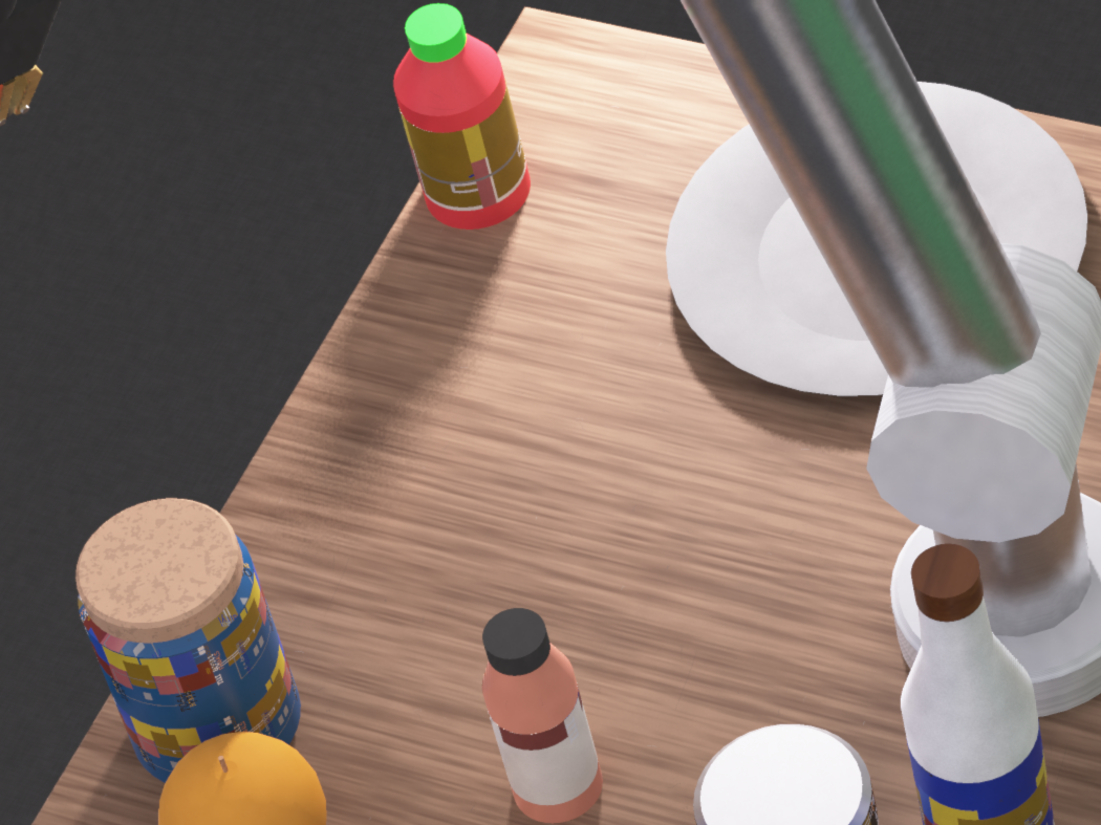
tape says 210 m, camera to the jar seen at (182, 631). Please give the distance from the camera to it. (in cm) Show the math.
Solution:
210 m can't be right, so I'll go by the picture.
Actual span ≈ 8.5 cm
Opposite edges: (99, 664), (268, 605)
Span in pixels = sqrt((268 - 99)^2 + (664 - 605)^2) = 179 px
Focal length ≈ 4710 px
Depth = focal length * actual span / span in pixels = 4710 * 8.5 / 179 = 223.7 cm
